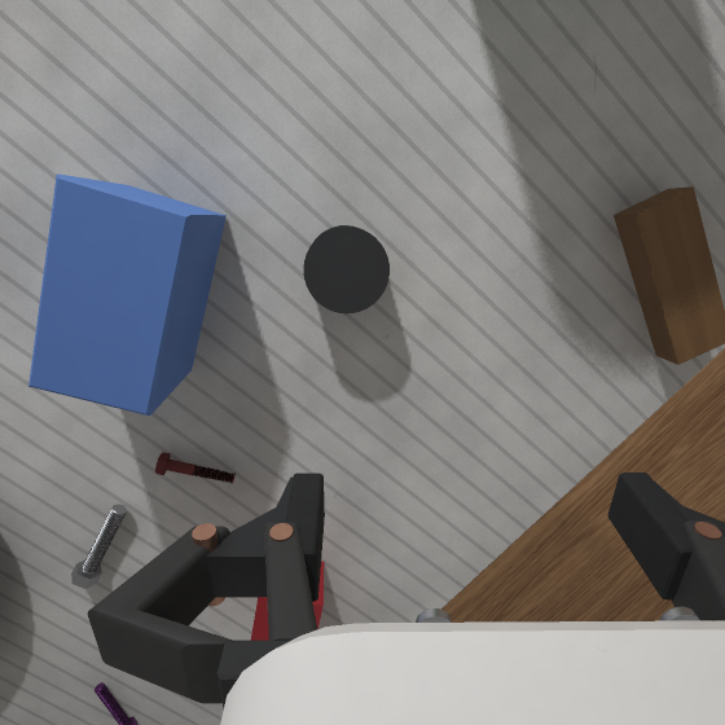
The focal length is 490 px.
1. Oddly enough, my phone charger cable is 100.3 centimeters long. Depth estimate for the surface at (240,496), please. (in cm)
26.9 centimeters.
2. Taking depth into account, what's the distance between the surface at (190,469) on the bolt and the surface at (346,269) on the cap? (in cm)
13.3 centimeters.
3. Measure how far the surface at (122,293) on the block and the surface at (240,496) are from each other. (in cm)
13.8 centimeters.
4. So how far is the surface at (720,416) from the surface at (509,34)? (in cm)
138 centimeters.
